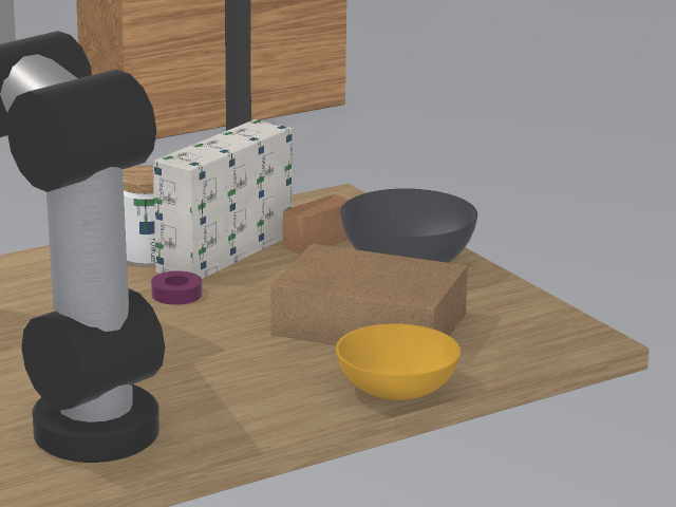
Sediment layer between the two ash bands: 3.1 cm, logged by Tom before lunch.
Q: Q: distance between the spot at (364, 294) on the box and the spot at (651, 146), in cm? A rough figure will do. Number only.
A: 303
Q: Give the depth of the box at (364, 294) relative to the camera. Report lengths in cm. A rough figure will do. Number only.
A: 233
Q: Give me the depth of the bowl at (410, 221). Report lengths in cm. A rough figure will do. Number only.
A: 264
